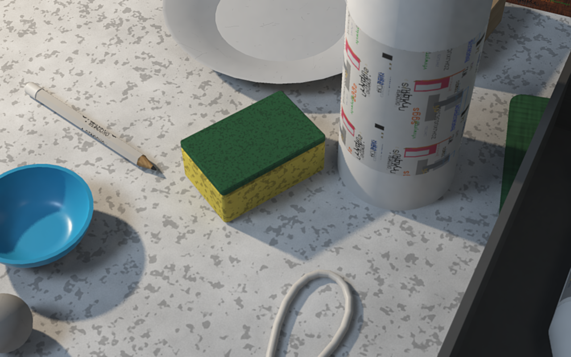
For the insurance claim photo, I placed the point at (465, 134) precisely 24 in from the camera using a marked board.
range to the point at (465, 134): 24 in
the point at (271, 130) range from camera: 22.3 in
